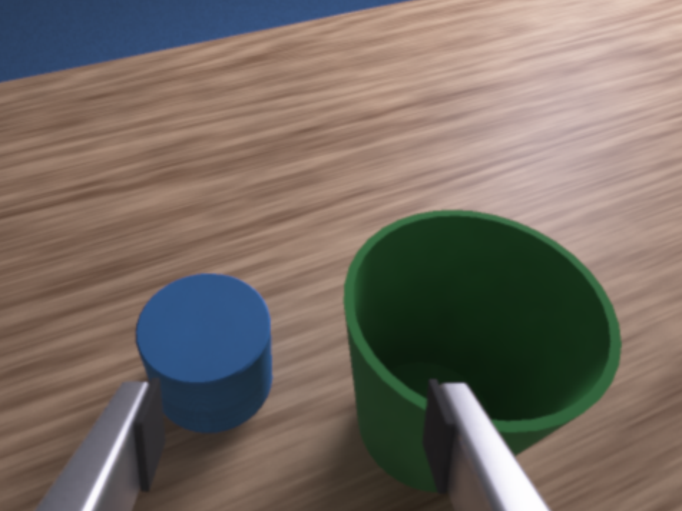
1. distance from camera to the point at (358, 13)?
18.6 inches.
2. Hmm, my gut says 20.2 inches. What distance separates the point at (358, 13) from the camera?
18.6 inches.
